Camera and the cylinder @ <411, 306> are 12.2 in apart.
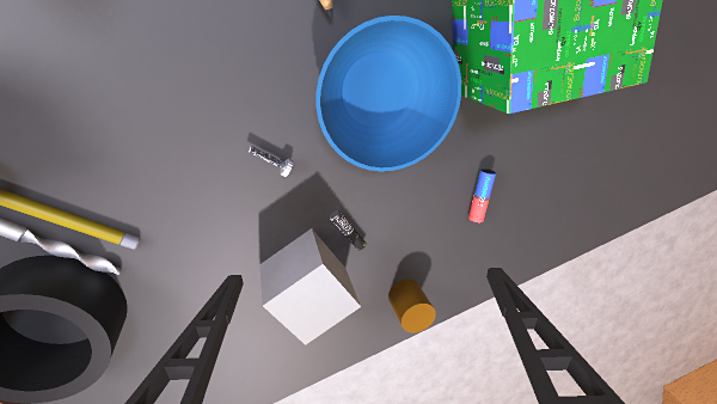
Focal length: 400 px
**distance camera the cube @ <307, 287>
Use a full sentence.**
Seen from the camera, the cube @ <307, 287> lies at a depth of 10.2 in.

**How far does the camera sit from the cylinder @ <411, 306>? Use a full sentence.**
The camera sees the cylinder @ <411, 306> at a depth of 12.2 in.

